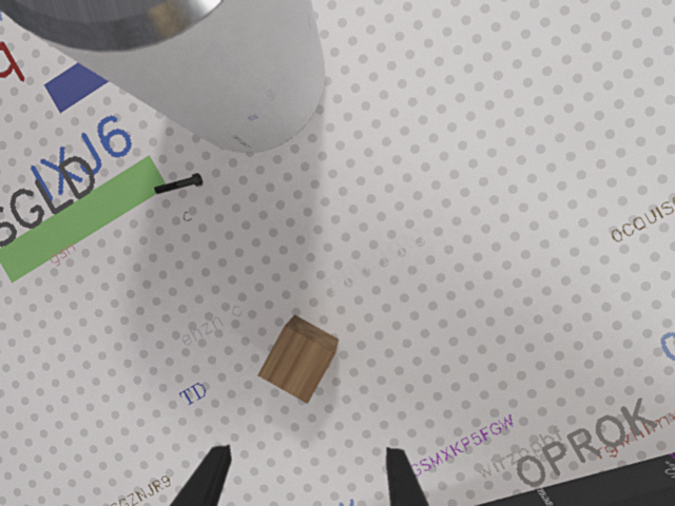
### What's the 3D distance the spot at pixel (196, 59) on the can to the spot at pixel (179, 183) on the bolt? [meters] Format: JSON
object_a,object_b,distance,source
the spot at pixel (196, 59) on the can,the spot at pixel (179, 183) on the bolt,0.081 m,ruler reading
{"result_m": 0.081}

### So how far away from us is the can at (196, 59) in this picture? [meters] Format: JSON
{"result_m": 0.076}

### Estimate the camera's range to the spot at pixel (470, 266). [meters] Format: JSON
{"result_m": 0.146}

